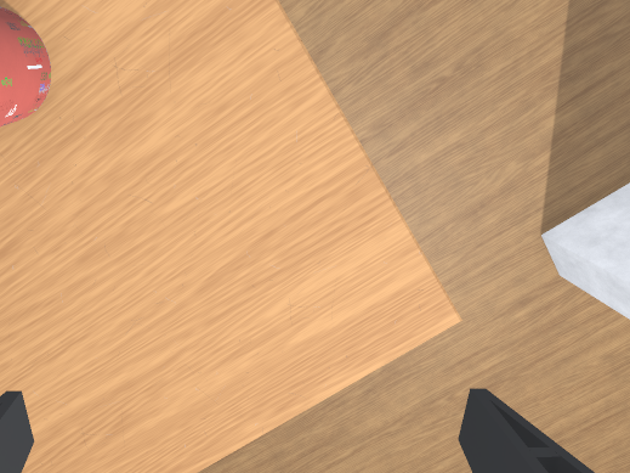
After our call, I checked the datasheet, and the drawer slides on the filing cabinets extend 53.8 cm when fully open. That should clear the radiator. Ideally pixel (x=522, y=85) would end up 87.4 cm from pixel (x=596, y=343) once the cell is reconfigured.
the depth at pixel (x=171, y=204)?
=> 32.8 cm.
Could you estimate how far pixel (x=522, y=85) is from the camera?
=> 130.4 cm.
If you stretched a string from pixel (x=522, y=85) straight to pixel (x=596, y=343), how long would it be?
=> 84 cm.
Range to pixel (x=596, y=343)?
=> 163.4 cm.
